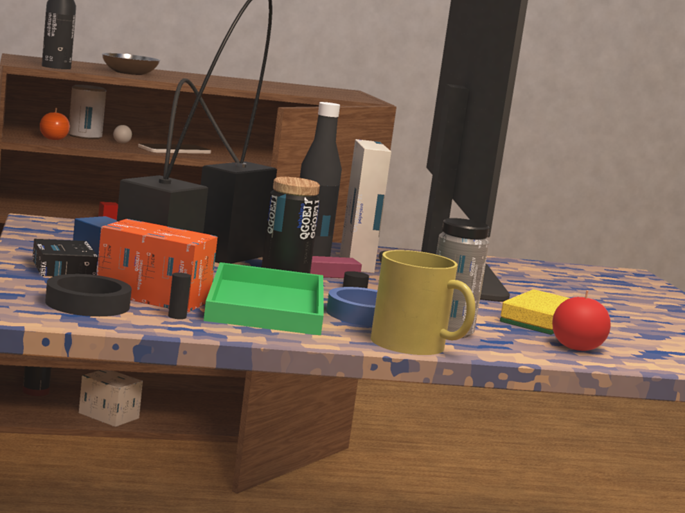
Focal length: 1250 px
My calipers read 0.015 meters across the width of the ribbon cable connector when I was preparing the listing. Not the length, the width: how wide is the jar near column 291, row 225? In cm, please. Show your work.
Depth ≈ 167.9 cm
Endpoints: (266, 221), (315, 227)
Apparent size = √((315 − 266)² + (227 − 221)²) = 49 px
True size = depth × apparent size / focal length = 167.9 × 49 / 1250 = 6.6 cm
